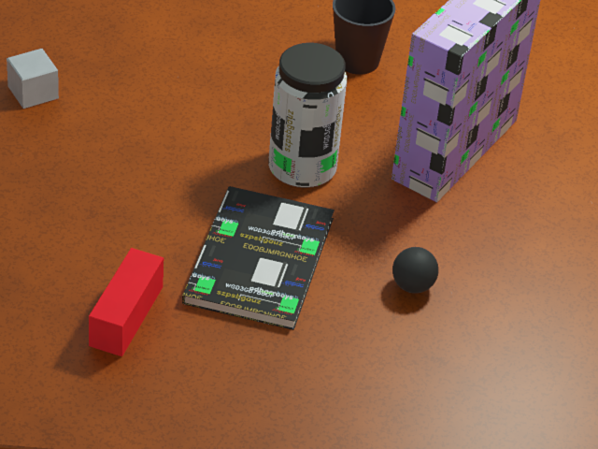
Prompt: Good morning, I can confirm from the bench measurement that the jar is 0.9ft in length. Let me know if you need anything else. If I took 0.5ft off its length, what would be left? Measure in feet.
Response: 0.4ft

